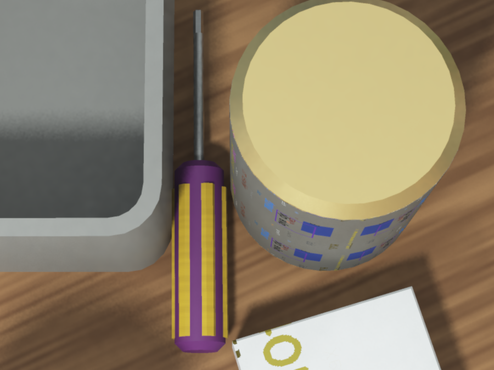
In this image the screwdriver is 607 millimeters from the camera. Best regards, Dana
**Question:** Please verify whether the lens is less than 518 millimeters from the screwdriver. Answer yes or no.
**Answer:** no

